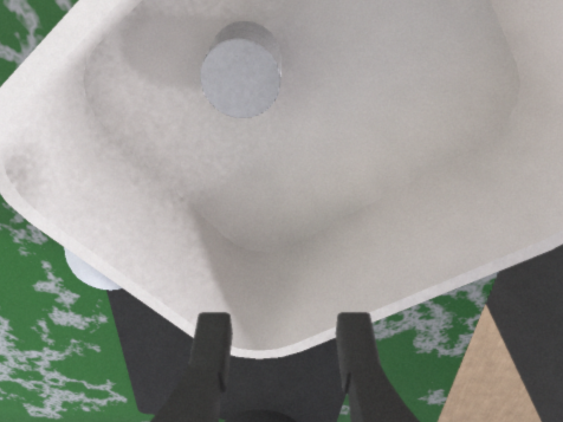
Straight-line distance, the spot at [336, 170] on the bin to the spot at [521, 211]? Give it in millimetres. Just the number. 102
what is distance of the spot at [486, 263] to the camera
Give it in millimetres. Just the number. 191
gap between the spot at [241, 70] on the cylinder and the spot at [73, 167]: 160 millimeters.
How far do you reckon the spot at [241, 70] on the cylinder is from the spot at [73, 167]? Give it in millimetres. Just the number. 160
